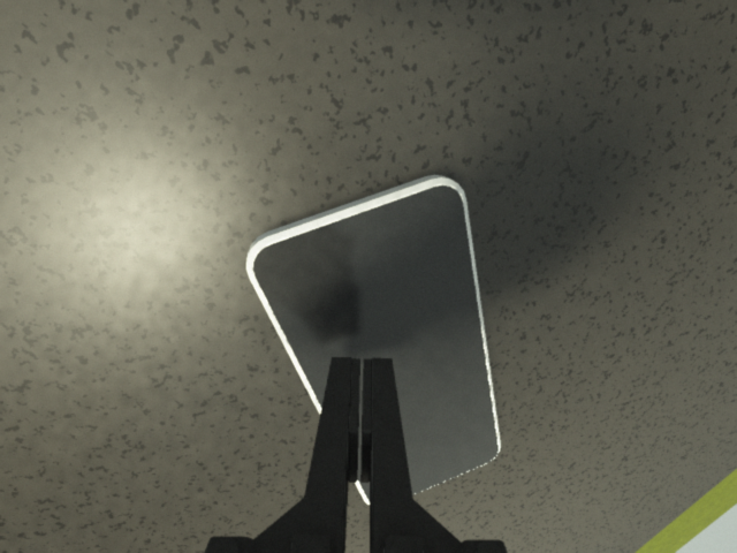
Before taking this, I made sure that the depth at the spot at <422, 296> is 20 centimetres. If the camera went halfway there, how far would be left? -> 10 centimetres
